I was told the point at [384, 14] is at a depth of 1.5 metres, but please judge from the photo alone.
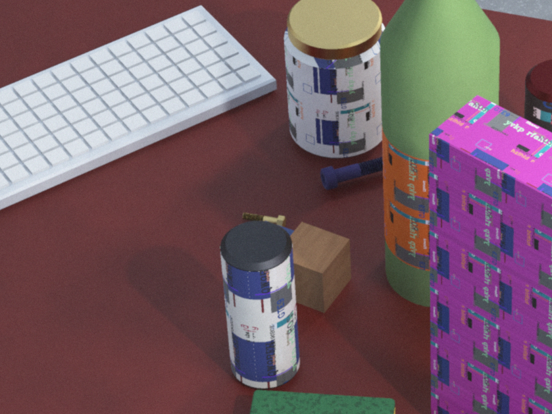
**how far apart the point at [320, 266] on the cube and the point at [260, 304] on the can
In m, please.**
approximately 0.11 metres

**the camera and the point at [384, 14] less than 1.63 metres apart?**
no

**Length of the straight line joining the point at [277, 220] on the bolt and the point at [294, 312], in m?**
approximately 0.17 metres

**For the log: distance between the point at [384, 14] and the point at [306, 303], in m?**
approximately 0.38 metres

